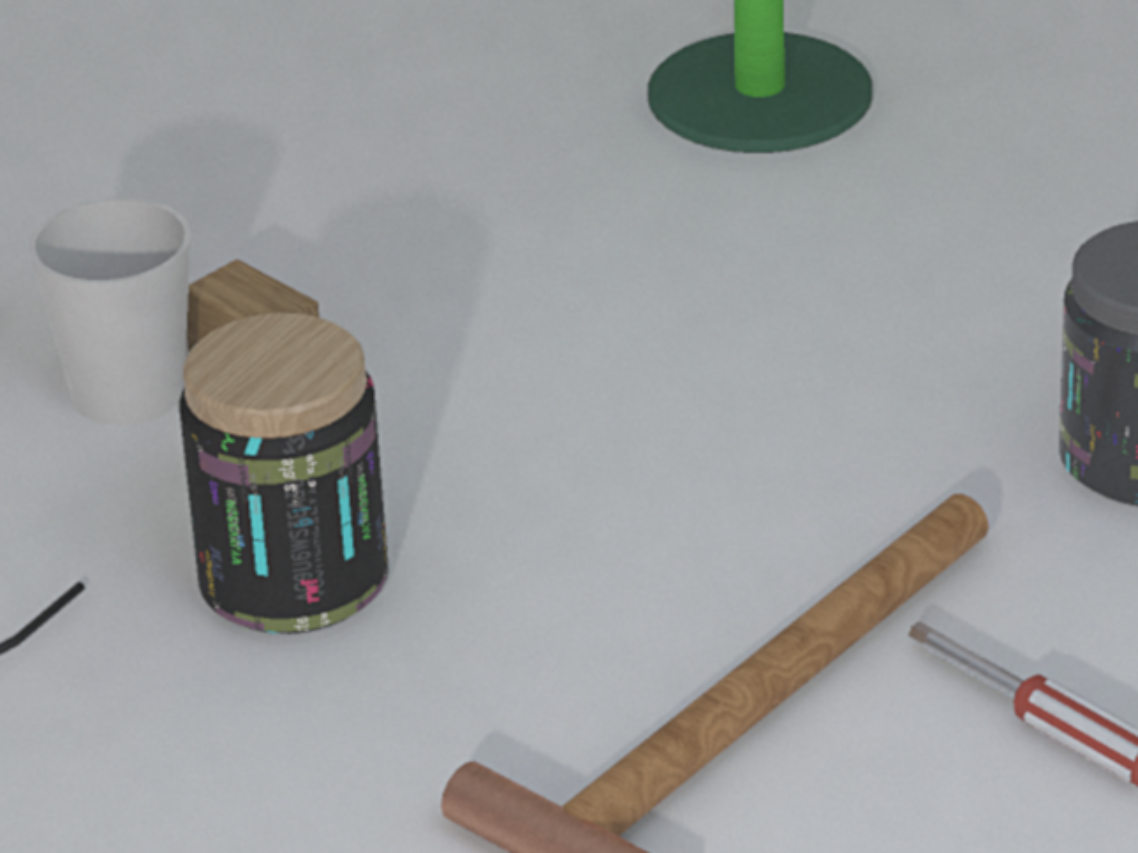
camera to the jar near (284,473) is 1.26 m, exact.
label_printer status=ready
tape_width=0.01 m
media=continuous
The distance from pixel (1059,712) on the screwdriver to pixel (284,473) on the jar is 0.25 m.
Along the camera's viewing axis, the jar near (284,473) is 1.26 m out.
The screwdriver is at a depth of 1.23 m.
